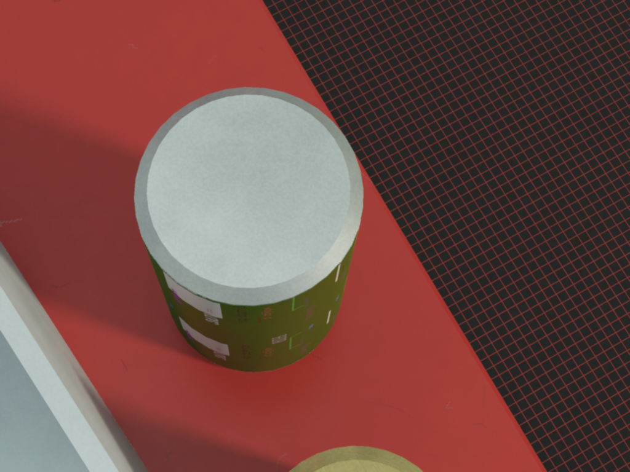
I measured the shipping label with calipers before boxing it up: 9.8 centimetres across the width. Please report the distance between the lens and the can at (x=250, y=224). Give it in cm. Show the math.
Physical size ~ 6.4 cm
Edges: (134, 201), (351, 253)
Size in pixels = sqrt((351 - 134)**2 + (253 - 201)**2) = 223 px
Focal length ~ 1240 px
Depth = focal length * physical size / size in pixels = 1240 * 6.4 / 223 = 35.6 cm
